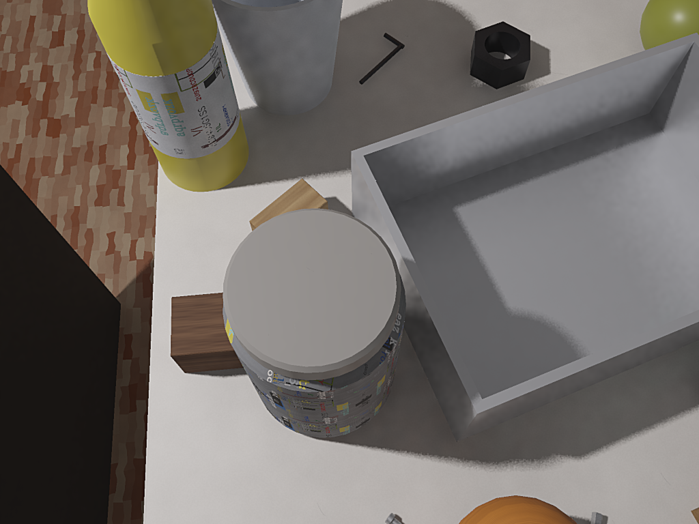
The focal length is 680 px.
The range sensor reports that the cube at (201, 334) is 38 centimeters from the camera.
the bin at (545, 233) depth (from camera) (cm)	44
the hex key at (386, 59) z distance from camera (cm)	50.1
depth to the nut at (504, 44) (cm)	49.9
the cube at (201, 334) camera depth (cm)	38
